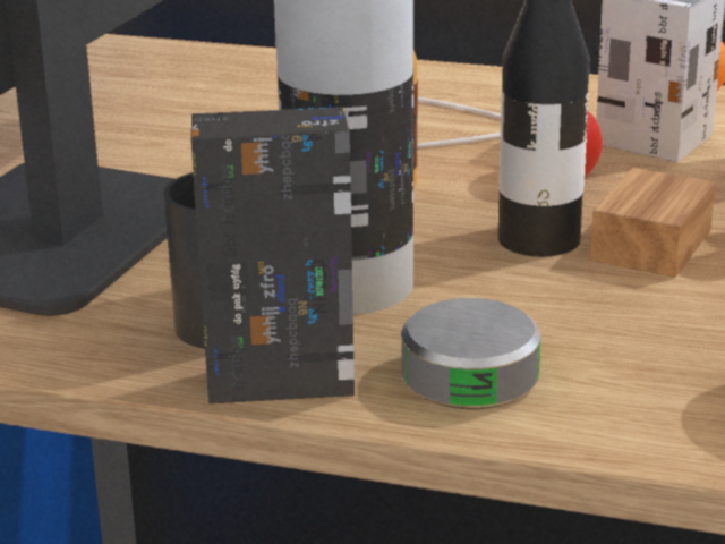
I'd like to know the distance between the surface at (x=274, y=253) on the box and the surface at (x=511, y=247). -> 27.2 centimetres.
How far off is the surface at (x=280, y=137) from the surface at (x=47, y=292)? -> 26.5 centimetres.
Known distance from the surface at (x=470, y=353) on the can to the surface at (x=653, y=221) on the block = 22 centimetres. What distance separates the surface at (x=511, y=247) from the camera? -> 116.6 centimetres.
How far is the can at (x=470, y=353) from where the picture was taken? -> 96.5 centimetres.
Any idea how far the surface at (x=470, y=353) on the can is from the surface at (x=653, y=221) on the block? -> 22 centimetres.
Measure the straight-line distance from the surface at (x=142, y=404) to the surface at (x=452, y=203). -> 35.5 centimetres.
